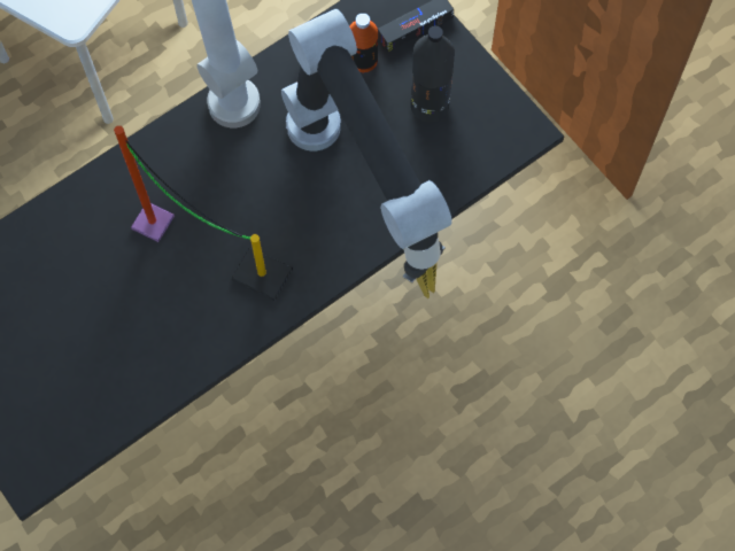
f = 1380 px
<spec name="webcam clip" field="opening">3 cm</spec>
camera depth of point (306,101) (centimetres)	290
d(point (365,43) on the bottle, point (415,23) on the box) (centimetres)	18
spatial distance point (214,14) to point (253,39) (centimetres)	137
